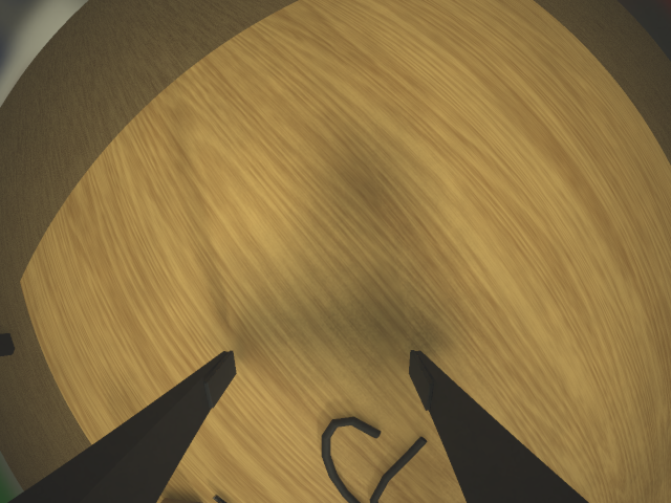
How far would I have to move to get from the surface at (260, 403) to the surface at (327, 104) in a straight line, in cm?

roughly 18 cm

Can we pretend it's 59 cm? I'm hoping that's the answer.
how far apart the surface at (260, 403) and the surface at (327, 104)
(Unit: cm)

roughly 18 cm

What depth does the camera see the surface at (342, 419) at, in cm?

roughly 13 cm

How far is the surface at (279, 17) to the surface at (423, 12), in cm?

roughly 11 cm

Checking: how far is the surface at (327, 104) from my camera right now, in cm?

roughly 16 cm

